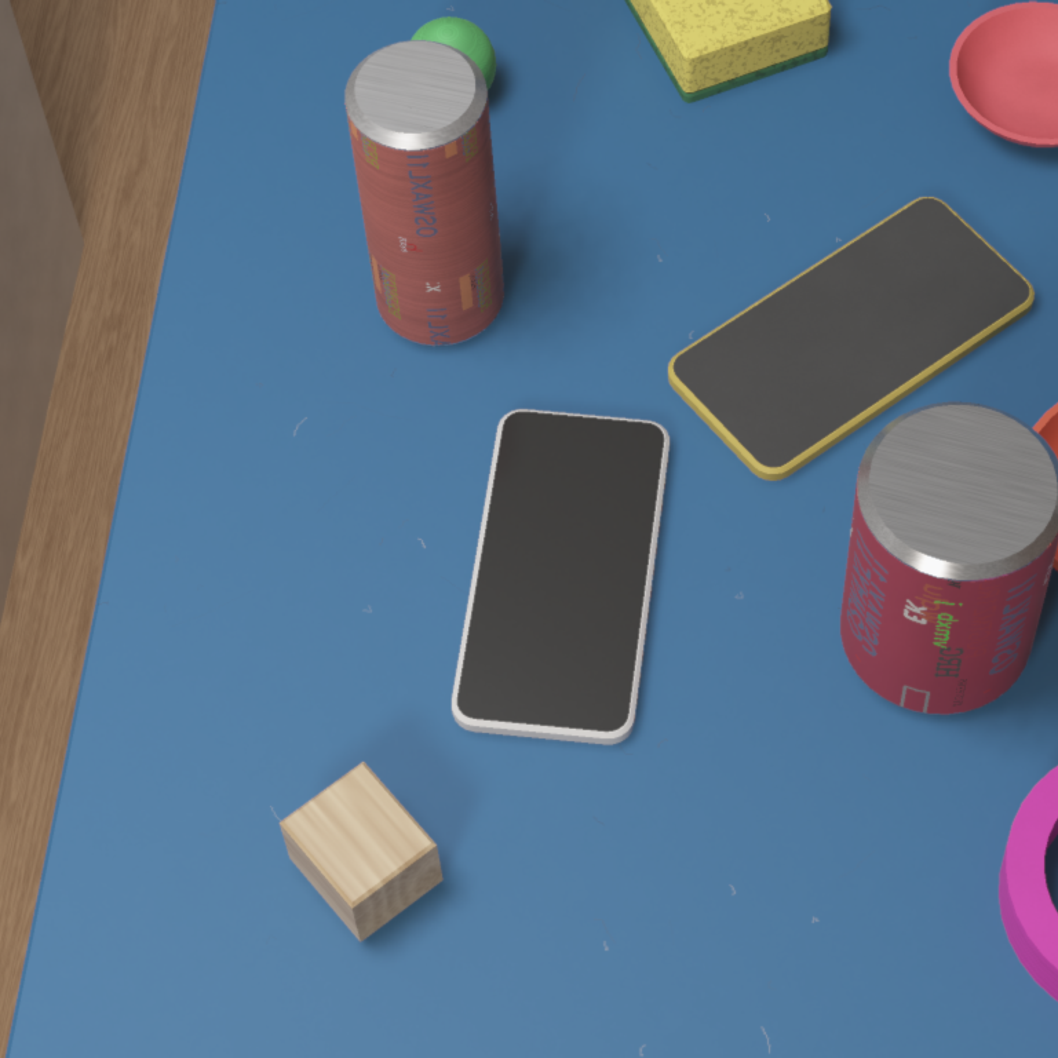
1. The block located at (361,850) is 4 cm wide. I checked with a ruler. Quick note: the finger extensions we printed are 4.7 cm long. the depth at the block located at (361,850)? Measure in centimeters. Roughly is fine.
88
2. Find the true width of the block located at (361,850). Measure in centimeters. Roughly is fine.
4
